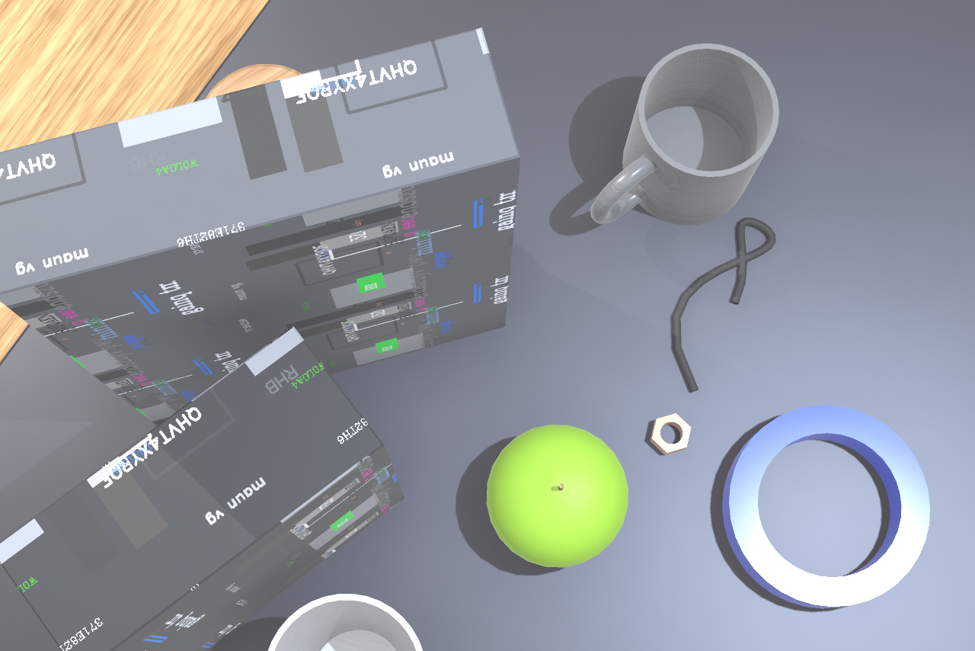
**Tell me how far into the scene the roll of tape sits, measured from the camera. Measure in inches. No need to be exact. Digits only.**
33

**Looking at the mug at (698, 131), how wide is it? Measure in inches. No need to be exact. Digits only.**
3

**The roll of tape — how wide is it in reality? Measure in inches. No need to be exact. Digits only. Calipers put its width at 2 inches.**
2

